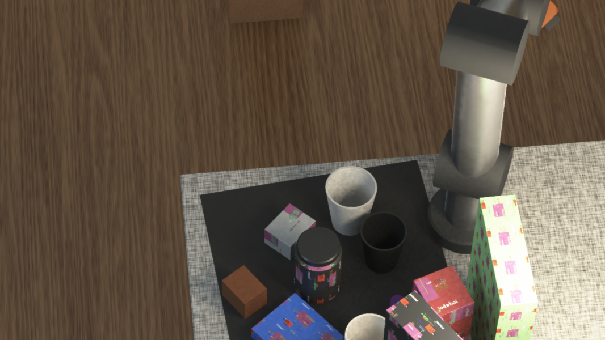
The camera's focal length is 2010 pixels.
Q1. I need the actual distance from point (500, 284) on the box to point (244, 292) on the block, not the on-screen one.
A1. approx. 0.49 meters

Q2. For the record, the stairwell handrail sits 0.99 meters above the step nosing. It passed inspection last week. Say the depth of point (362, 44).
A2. approx. 4.66 meters

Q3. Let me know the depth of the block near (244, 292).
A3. approx. 3.25 meters

